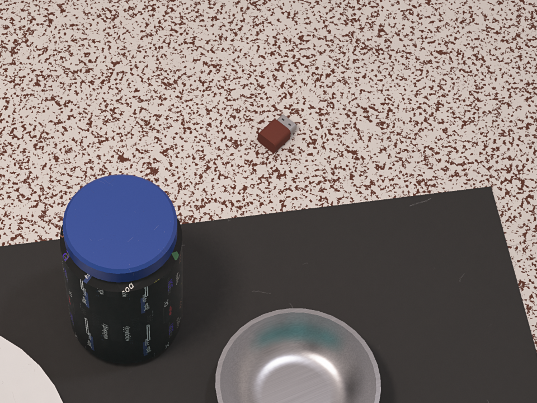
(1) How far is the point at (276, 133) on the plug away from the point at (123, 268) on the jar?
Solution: Looks like 23 centimeters.
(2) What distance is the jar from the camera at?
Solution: Looks like 95.6 centimeters.
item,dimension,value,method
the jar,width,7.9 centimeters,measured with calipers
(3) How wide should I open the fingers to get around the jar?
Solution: 7.9 centimeters wide.
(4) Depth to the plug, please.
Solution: That's 124.8 centimeters.
